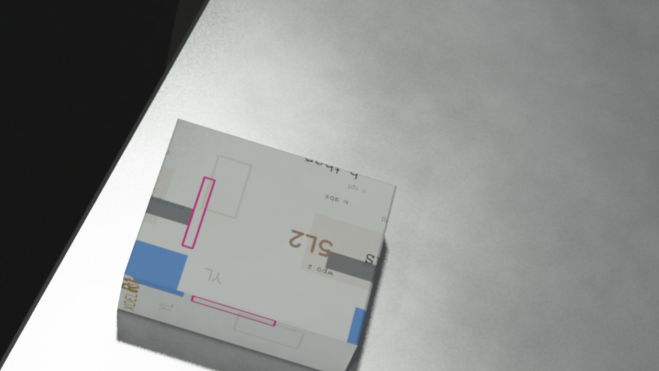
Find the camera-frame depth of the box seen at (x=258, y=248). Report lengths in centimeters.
56.2
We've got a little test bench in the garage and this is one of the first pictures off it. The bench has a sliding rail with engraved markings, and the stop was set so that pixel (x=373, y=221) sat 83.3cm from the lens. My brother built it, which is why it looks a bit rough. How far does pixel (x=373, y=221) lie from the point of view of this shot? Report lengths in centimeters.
83.3
